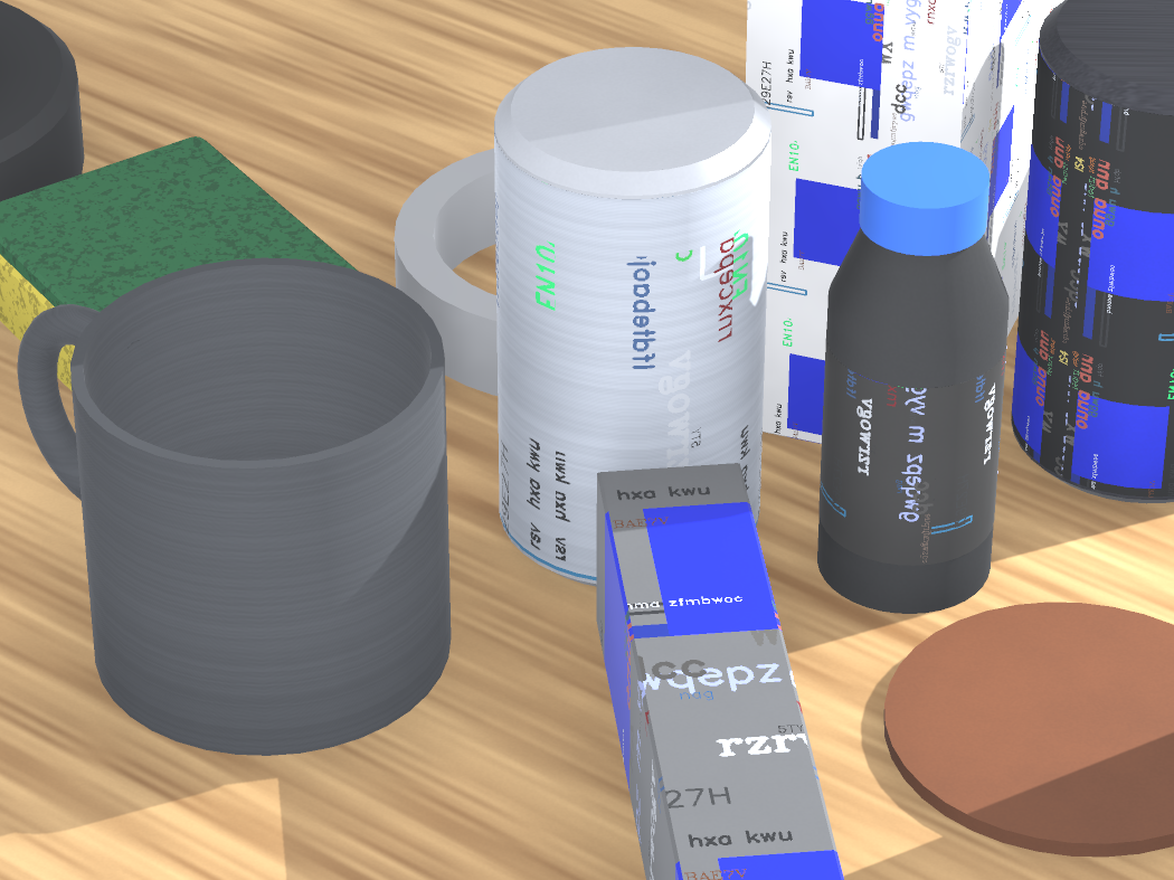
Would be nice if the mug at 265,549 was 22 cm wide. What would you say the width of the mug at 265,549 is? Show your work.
Depth ≈ 97.5 cm
Edges: (86, 556), (446, 454)
Size in pixels = √((446 - 86)² + (556 - 454)²) = 374 px
Focal length ≈ 4140 px
Actual size = depth × size in pixels / focal length = 97.5 × 374 / 4140 = 8.8 cm
